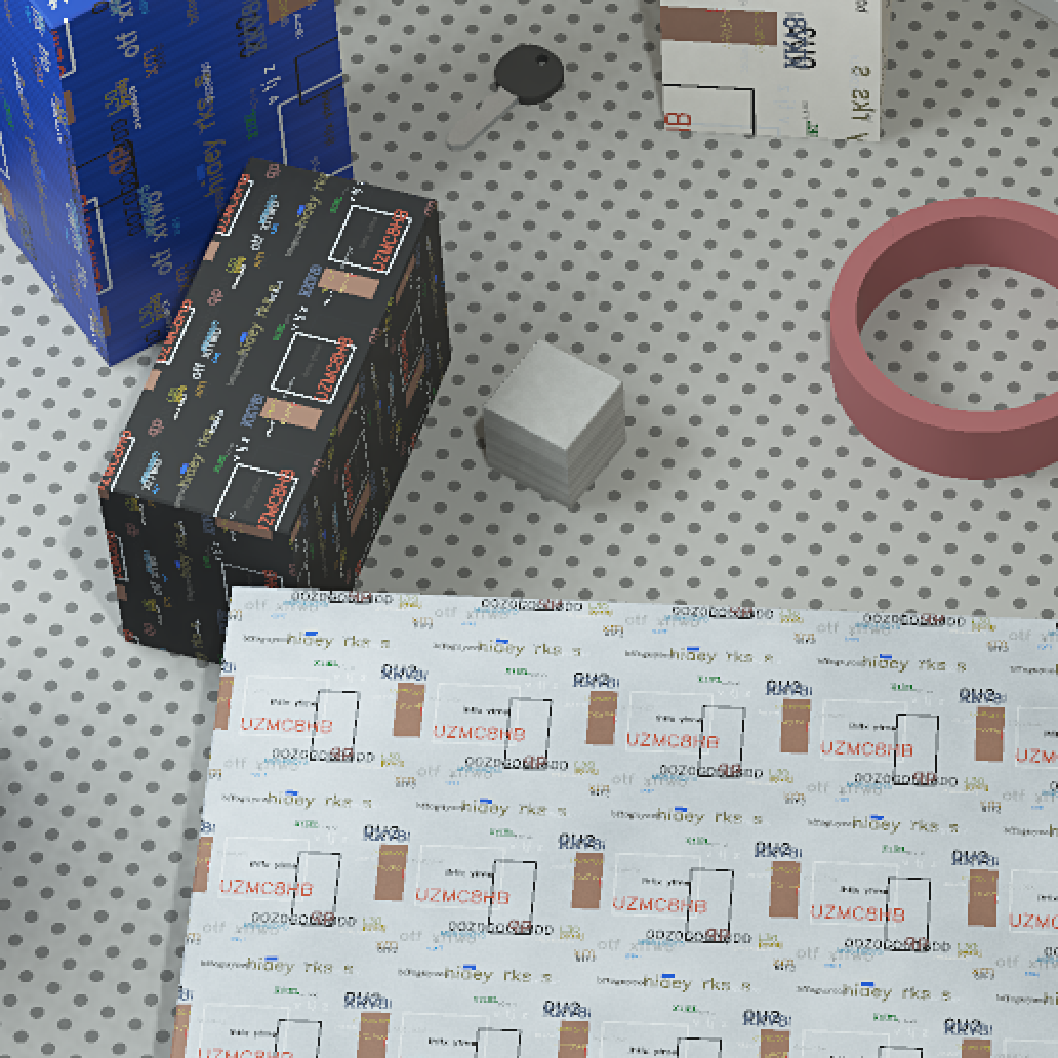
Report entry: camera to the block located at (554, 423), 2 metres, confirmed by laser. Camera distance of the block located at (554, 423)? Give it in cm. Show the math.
Depth: about 200.0 cm (as stated)
No estimate is needed, so the answer is 200.0 cm.
